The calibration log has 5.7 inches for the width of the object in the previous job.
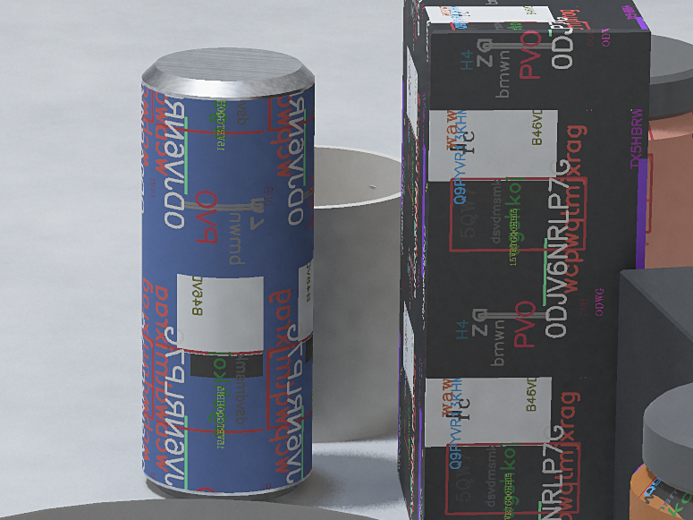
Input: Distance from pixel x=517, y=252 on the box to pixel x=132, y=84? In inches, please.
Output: 25.2 inches
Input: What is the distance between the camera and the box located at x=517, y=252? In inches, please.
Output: 52.2 inches
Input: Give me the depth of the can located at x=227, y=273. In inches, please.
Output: 54.8 inches
